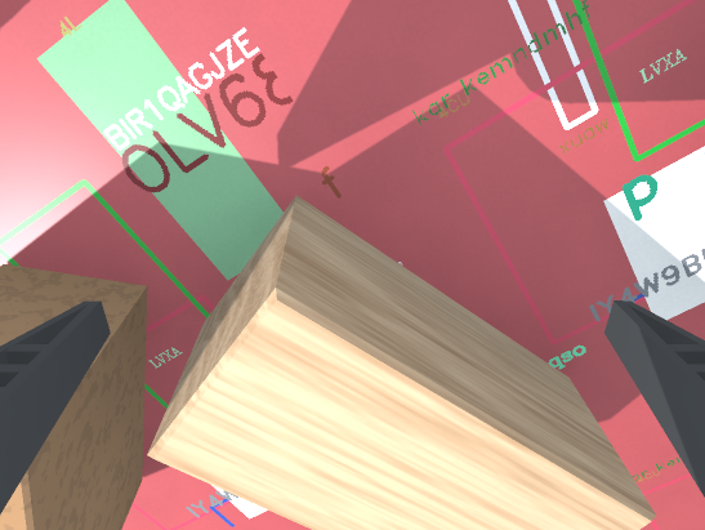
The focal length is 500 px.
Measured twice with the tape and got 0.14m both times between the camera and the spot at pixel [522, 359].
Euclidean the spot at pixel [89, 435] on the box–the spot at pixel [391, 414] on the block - 0.069m
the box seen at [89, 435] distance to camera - 0.113m
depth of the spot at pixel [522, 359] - 0.14m
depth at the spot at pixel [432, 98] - 0.117m
